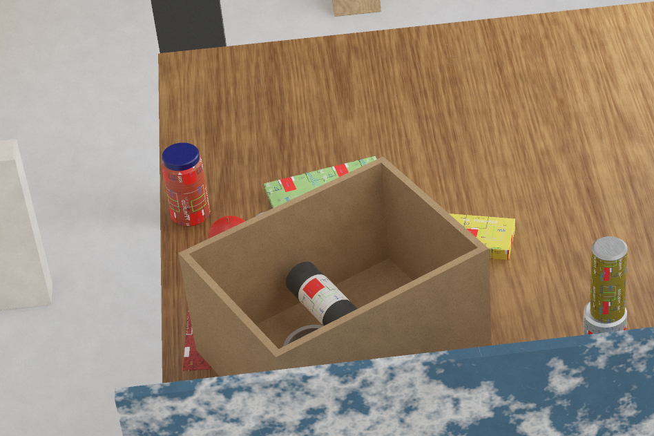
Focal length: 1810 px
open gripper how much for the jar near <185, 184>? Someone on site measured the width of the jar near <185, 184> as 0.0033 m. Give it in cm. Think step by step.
0.0033 m can't be right, so I'll go by the picture.
Depth: about 324.3 cm
Opposite edges: (166, 187), (204, 181)
Span in the image = sqrt((204 - 166)^2 + (187 - 181)^2) = 38 px
Actual span = depth * span in the image / focal length = 324.3 * 38 / 1810 = 6.8 cm
